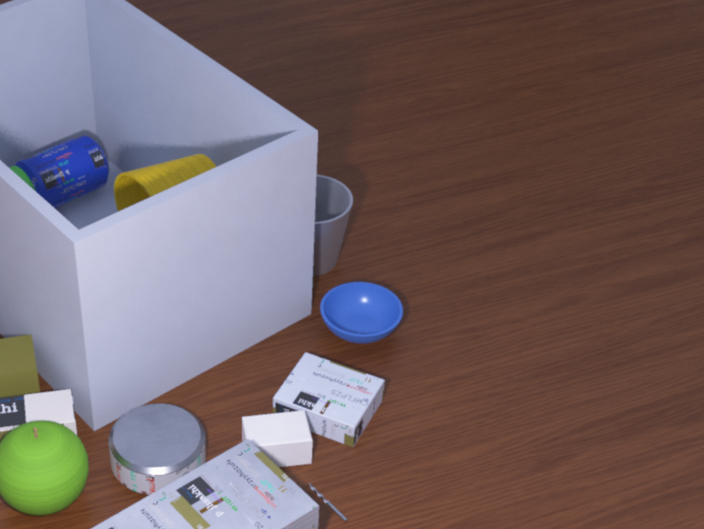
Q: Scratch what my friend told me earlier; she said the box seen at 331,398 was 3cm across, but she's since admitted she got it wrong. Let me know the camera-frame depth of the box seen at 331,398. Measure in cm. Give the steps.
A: True span ≈ 8.6 cm
Opposite edges: (285, 382), (373, 415)
Apparent span = √((373 − 285)² + (415 − 382)²) = 94 px
Focal length ≈ 1370 px
Distance = focal length × true span / apparent span = 1370 × 8.6 / 94 = 125.3 cm
